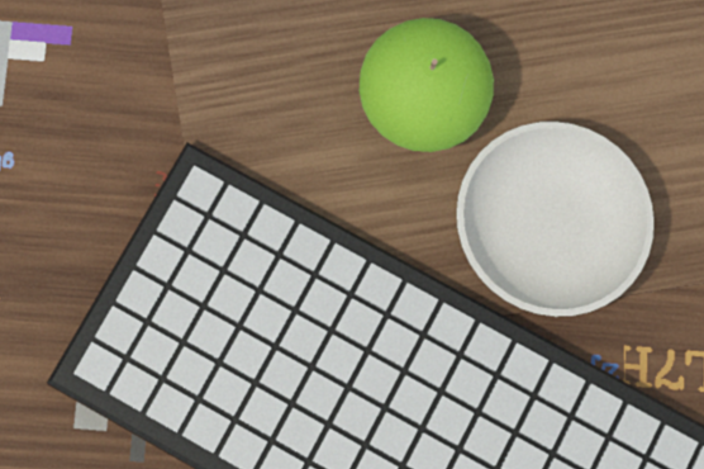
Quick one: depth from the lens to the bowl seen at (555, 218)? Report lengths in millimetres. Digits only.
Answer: 937
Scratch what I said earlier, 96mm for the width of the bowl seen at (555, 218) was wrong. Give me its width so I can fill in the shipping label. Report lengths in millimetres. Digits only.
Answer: 91
